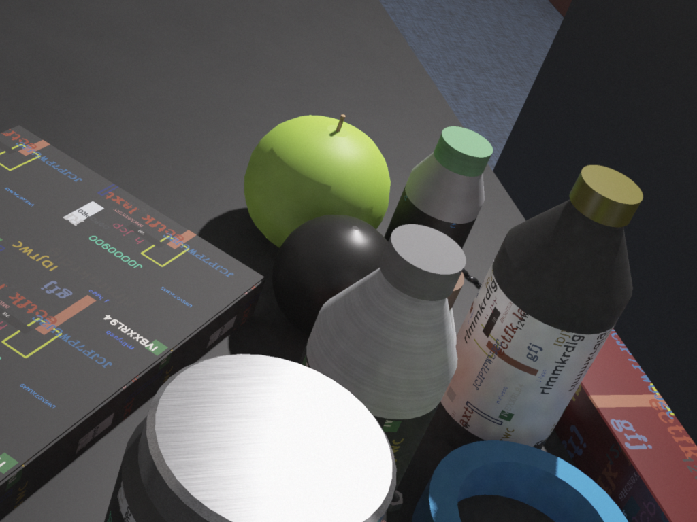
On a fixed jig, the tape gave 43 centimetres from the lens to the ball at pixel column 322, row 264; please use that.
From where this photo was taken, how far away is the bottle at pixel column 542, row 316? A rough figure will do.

39 centimetres

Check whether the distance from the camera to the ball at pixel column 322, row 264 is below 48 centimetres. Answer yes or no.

yes

